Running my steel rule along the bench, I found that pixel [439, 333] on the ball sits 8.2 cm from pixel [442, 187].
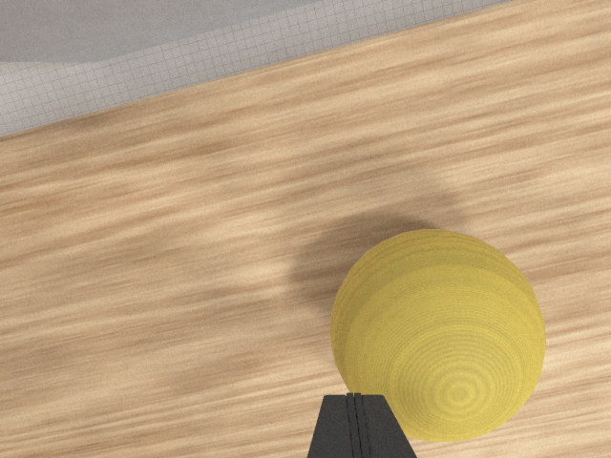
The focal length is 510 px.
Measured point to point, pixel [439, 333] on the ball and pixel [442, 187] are 8.2 cm apart.
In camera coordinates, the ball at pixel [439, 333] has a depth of 15.9 cm.
